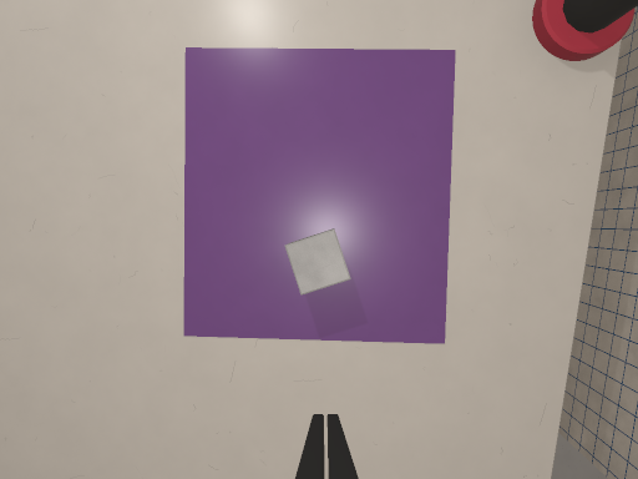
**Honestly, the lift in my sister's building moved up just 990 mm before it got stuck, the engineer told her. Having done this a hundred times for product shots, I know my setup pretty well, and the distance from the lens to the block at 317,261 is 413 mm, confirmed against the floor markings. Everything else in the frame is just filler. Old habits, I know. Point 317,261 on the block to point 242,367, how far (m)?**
About 0.173 m

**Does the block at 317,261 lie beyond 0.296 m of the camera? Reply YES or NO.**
YES

